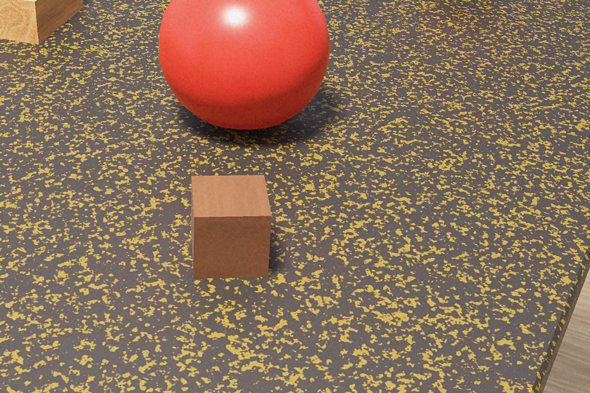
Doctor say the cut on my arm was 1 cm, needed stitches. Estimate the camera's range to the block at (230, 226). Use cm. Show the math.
Real span ≈ 3.0 cm
Opposite edges: (191, 227), (270, 226)
Apparent span = sqrt((270 - 191)^2 + (227 - 226)^2) = 79 px
Focal length ≈ 950 px
Distance from the camera = focal length * real span / apparent span = 950 * 3.0 / 79 = 36.1 cm
